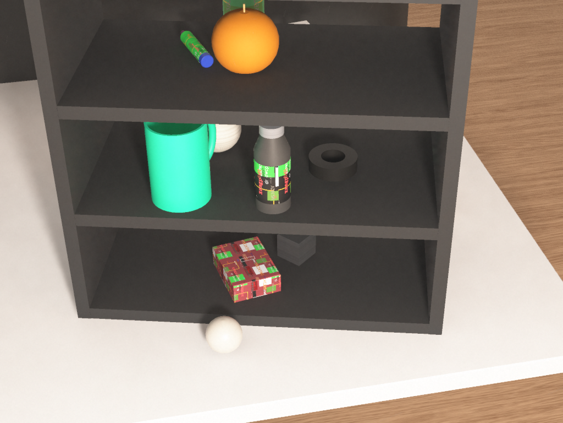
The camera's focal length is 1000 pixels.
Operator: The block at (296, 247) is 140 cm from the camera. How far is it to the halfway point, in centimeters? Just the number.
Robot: 70
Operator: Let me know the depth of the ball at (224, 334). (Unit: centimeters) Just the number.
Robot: 127
